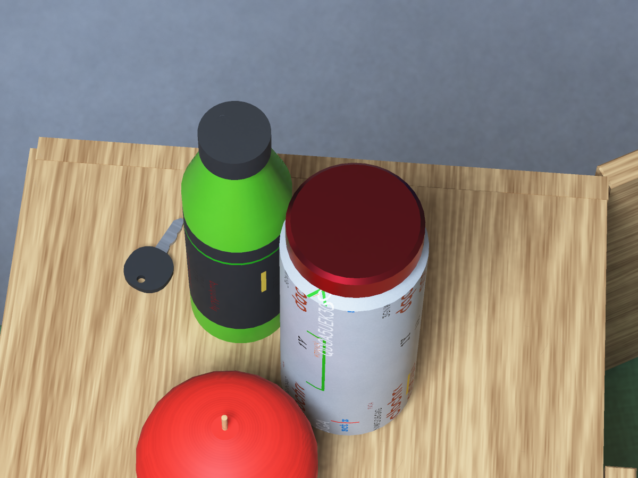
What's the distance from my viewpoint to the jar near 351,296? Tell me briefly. 88.5 cm from the camera.
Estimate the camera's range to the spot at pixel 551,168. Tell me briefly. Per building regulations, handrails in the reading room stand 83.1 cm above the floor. About 219.8 cm.
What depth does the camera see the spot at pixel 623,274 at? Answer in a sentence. The depth is 116.7 cm.
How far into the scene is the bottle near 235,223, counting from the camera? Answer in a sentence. The depth is 93.2 cm.
